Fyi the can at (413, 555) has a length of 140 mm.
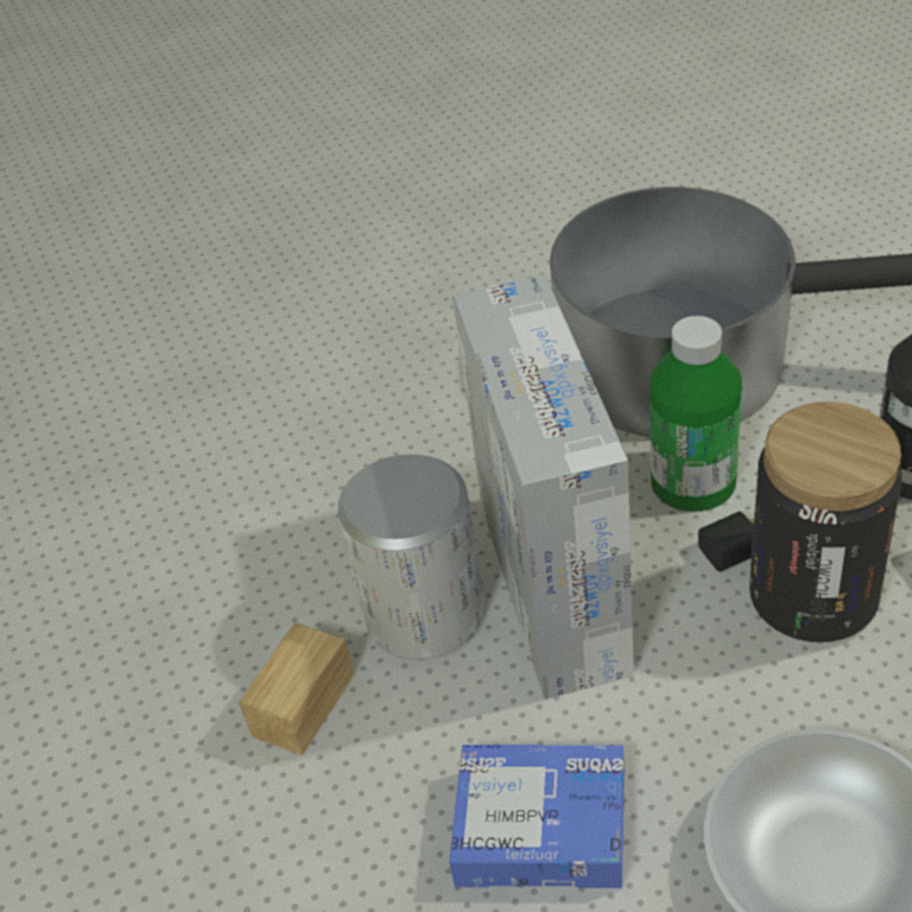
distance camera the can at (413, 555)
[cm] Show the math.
Real size = 14.0 cm, as given
Edges: (391, 456), (440, 654)
Apparent size = sqrt((440 - 391)^2 + (654 - 456)^2) = 204 px
Focal length ≈ 1380 px
Distance from the camera = focal length * real size / apparent size = 1380 * 14.0 / 204 = 94.7 cm
